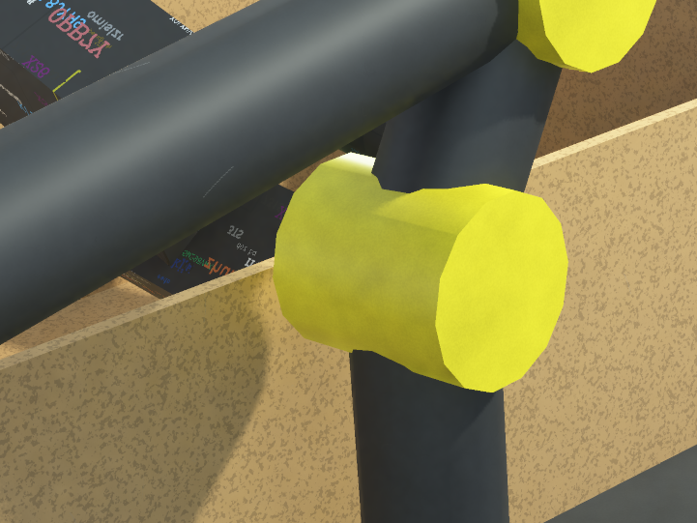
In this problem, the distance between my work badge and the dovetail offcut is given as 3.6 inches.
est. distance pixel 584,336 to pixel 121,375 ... 10 inches.
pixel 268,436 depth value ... 36 inches.
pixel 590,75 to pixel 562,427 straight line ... 14 inches.
